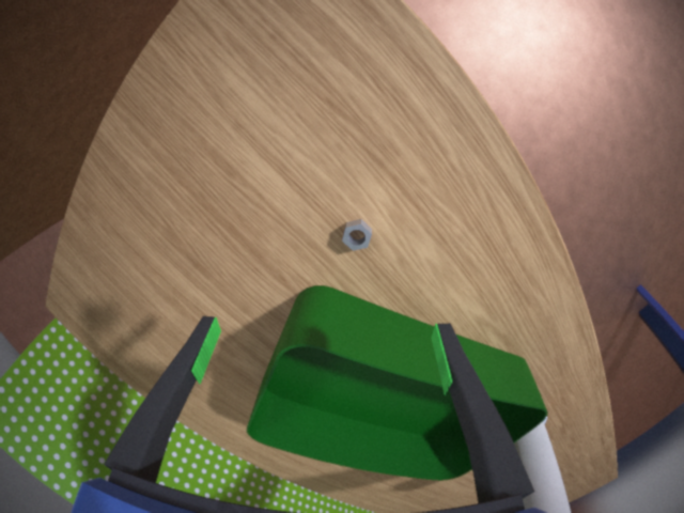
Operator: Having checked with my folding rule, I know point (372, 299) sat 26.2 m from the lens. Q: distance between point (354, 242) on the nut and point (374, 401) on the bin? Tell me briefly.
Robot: Approximately 20.3 cm.
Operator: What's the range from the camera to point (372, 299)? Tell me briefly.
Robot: 26.2 m can't be right. It looks like about 26.2 cm.
